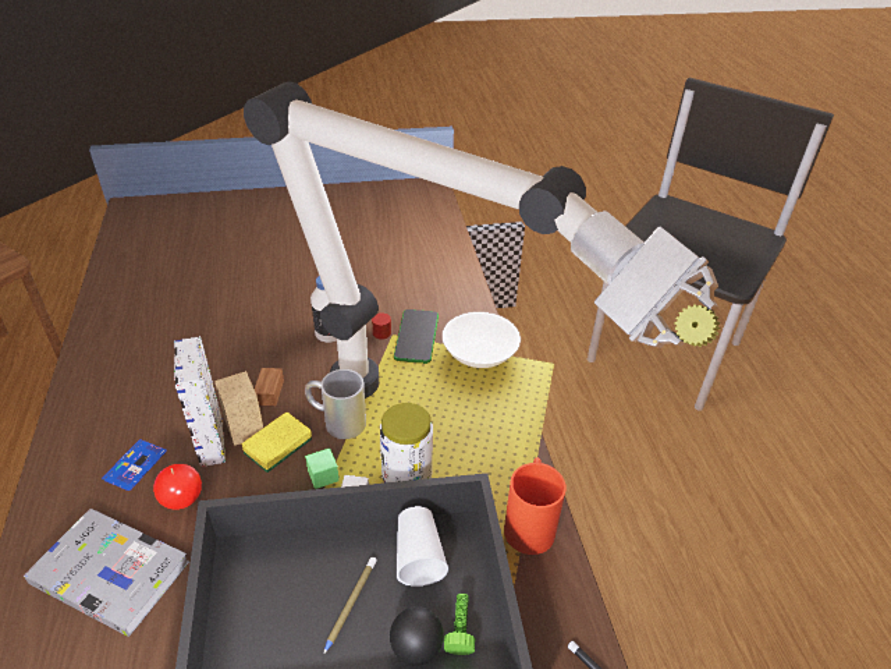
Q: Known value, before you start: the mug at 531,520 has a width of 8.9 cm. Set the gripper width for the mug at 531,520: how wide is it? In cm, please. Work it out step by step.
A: True size ≈ 8.9 cm (given)
No estimate is needed, so the answer is 8.9 cm.
